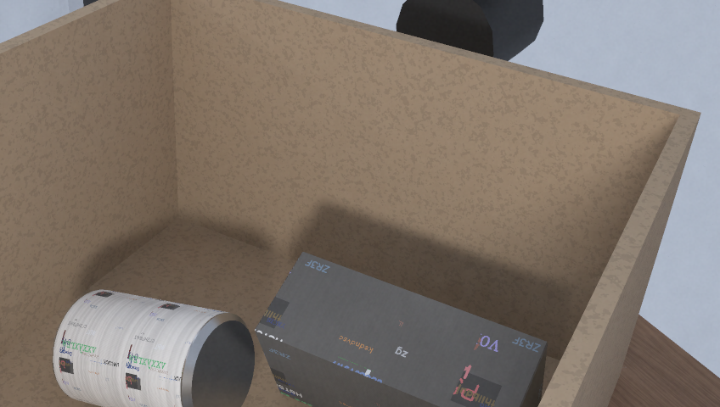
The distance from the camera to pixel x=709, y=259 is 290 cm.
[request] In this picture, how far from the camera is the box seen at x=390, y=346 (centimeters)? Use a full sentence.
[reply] The camera is separated from the box seen at x=390, y=346 by 66.3 cm.
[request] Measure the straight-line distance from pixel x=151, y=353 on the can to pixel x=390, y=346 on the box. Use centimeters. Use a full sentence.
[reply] Pixel x=151, y=353 on the can and pixel x=390, y=346 on the box are 17 cm apart.
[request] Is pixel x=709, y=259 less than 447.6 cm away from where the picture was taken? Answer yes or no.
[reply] Yes.
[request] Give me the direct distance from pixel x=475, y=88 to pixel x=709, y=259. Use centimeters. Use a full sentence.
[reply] The 3D distance between pixel x=475, y=88 and pixel x=709, y=259 comes to 239.5 cm.
